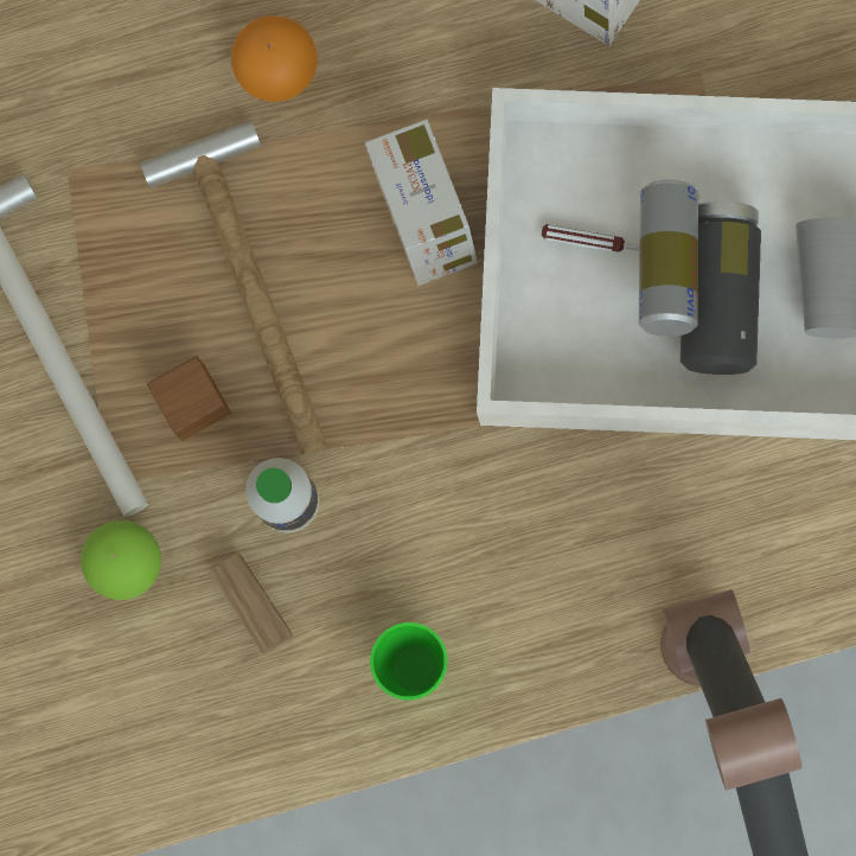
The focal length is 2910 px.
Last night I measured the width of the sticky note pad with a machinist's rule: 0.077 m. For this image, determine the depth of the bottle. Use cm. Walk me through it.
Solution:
Physical span ~ 5.6 cm
Edge pixels: (260, 517), (305, 472)
Apparent span = sqrt((305 - 260)**2 + (517 - 472)**2) = 64 px
Depth = focal length * physical span / apparent span = 2910 * 5.6 / 64 = 254.6 cm
